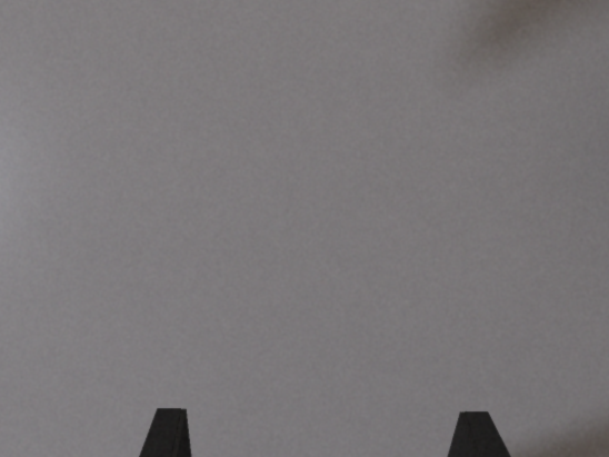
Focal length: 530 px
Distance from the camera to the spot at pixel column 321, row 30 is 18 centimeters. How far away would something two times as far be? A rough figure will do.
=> That comes to 36 centimeters.
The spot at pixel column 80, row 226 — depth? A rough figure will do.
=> 21 centimeters.
